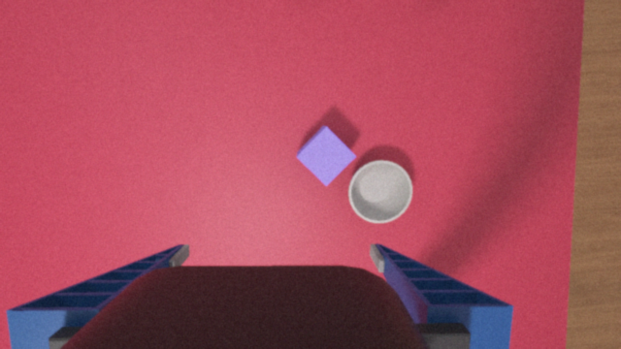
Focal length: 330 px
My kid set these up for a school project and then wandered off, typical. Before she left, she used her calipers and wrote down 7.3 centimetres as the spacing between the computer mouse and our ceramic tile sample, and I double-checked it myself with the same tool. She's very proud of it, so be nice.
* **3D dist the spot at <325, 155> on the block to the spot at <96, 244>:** 34.7 centimetres
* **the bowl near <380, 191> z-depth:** 45.8 centimetres
